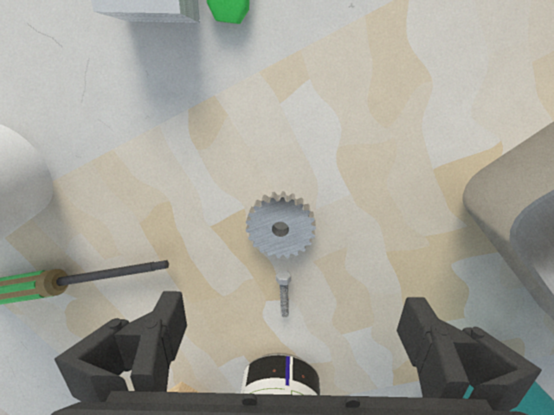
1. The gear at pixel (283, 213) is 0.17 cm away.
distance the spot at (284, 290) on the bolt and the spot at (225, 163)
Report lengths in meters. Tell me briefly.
Straight line: 0.096 meters.
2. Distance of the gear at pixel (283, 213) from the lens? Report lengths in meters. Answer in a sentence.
About 0.165 meters, going by the photo. Is 0.17 cm a typo?
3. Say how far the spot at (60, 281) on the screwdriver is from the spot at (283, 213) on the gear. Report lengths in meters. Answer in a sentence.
I'd say 0.167 meters.
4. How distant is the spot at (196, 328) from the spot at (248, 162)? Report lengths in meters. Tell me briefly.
Just about 0.148 meters.
